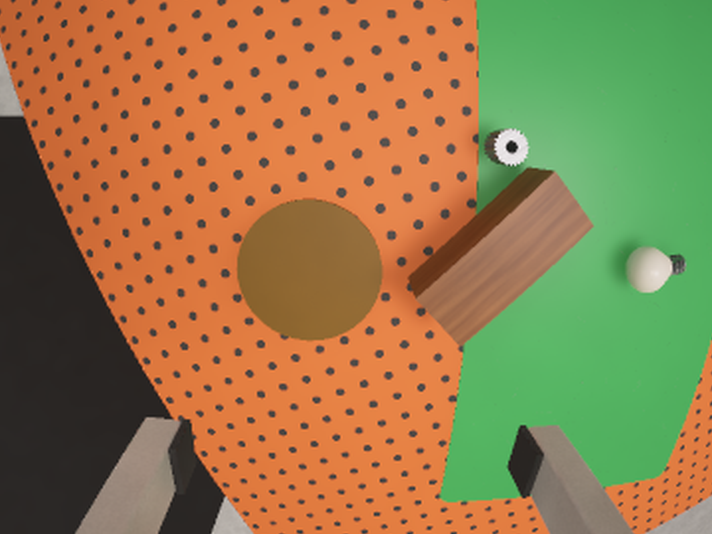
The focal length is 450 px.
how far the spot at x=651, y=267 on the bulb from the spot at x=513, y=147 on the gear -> 0.121 m
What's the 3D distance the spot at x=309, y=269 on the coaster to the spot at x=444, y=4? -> 0.186 m
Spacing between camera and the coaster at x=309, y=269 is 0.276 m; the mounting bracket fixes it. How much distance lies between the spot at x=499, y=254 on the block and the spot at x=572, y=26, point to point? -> 0.16 m
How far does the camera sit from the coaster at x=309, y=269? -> 0.276 m
